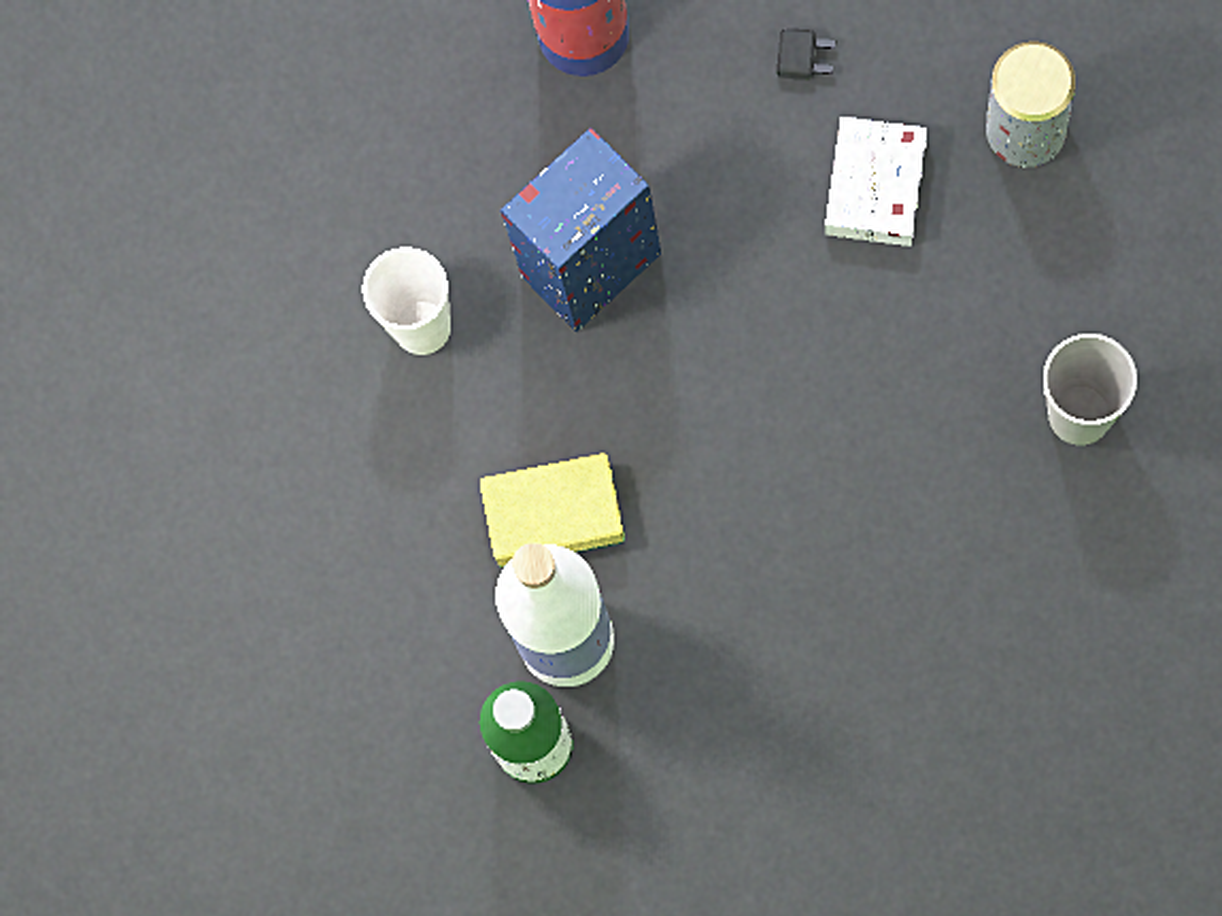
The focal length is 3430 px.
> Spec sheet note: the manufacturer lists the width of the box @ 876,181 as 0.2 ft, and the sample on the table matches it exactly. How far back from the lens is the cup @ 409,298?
8.1 ft.
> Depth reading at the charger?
8.2 ft.
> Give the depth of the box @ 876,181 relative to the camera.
8.1 ft.
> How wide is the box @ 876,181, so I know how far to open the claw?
0.2 ft.
